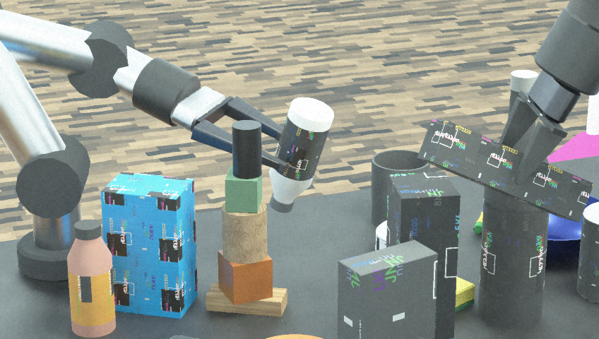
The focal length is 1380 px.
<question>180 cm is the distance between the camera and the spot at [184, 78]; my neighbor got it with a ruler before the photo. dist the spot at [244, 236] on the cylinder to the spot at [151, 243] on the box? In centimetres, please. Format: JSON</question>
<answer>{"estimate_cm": 11}</answer>
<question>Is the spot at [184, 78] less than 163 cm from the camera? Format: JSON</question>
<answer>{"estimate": false}</answer>
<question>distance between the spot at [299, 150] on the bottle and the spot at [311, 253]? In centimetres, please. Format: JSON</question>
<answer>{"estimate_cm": 18}</answer>
